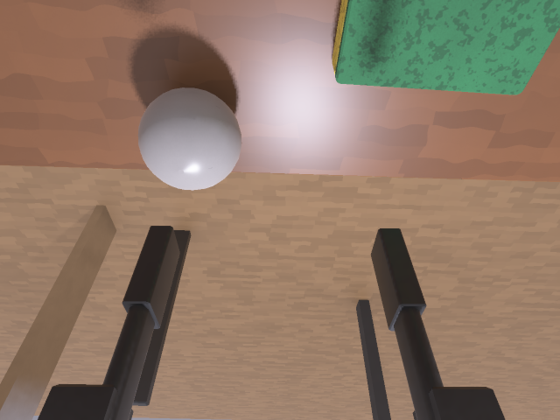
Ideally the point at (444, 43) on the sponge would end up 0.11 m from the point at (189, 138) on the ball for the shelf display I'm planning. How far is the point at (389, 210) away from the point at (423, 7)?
1.474 m

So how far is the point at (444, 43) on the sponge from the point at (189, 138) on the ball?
0.13 m

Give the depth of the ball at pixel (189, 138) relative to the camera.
0.174 m

